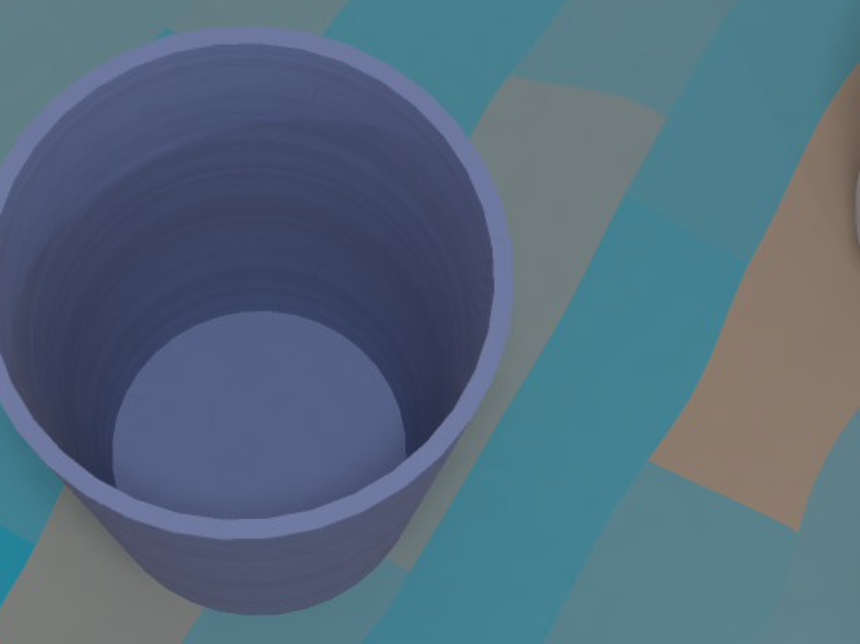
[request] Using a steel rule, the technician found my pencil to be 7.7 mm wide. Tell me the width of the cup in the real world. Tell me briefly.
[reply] Approximately 82 mm.
